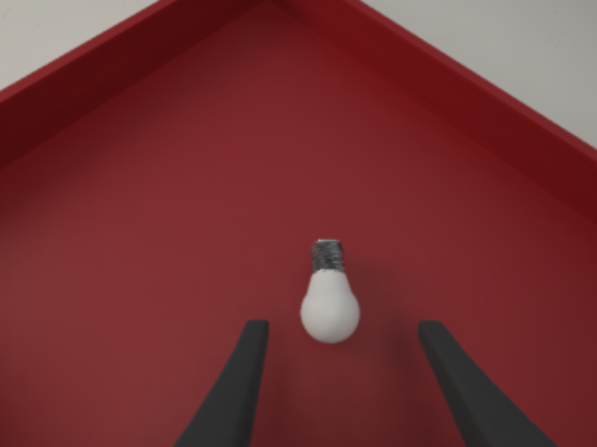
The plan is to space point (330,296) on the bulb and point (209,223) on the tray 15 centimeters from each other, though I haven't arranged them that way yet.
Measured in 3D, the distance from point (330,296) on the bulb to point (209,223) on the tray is 7 centimeters.
